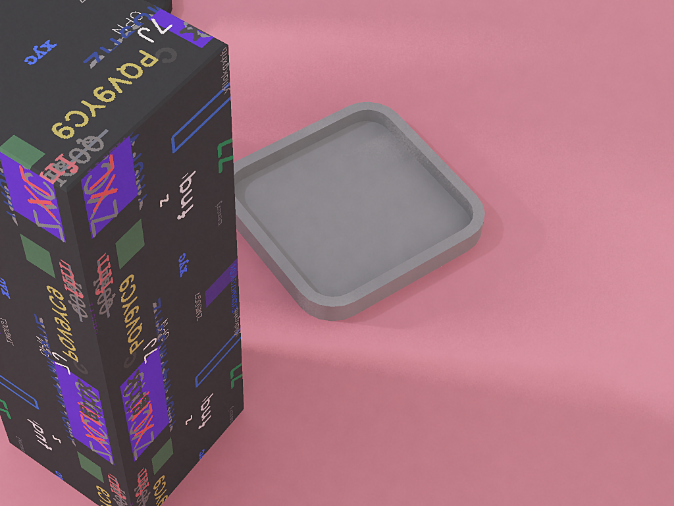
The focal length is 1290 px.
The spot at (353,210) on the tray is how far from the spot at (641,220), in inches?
5.3
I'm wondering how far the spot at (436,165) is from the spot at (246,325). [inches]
4.7
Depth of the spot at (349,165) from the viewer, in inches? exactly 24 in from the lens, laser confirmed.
24
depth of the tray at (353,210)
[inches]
23.4
